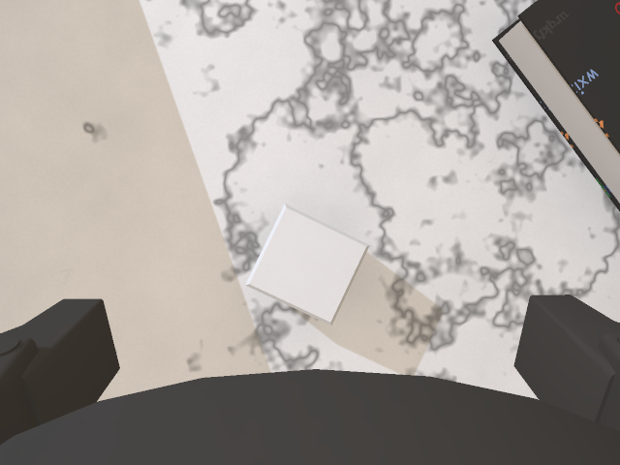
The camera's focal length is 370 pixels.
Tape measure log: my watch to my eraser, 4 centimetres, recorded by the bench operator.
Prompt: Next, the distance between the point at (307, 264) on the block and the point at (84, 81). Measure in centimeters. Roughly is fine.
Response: 11 centimetres

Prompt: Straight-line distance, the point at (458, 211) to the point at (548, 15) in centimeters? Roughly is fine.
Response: 8 centimetres

